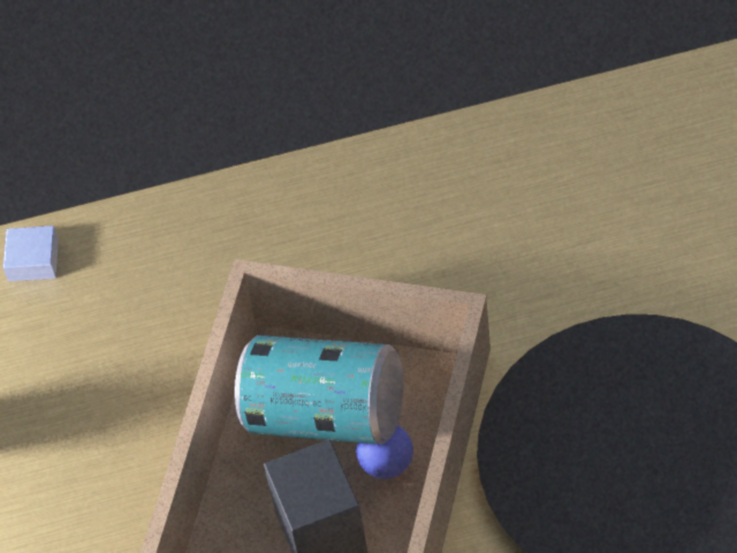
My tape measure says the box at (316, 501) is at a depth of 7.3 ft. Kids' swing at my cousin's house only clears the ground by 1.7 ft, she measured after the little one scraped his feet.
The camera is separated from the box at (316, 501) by 7.3 ft.
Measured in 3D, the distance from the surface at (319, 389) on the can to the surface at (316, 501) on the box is 0.3 ft.
